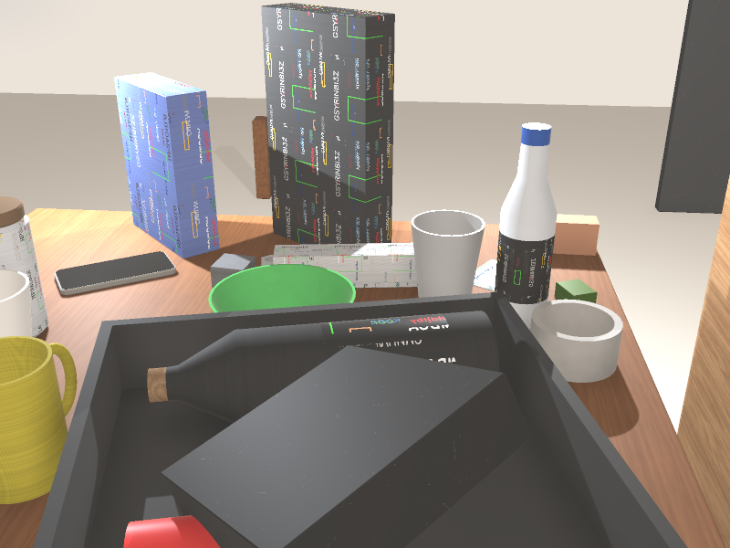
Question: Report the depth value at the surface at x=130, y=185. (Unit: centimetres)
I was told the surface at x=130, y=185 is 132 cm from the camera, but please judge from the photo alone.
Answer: around 115.6 cm

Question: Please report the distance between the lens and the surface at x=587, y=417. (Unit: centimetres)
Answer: around 60.7 cm

